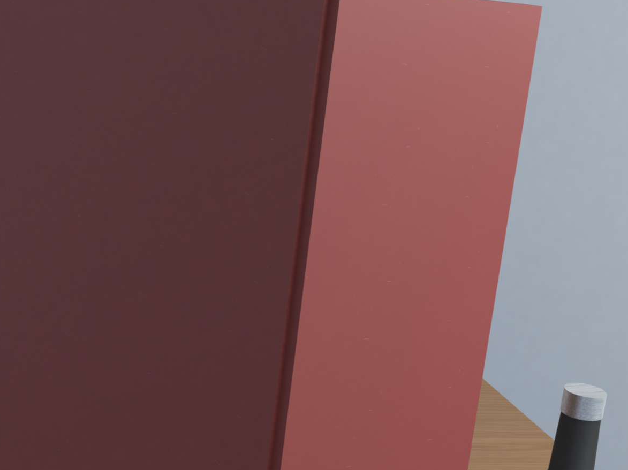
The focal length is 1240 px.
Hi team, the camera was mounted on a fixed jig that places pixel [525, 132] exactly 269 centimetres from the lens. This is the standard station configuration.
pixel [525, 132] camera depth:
269 centimetres
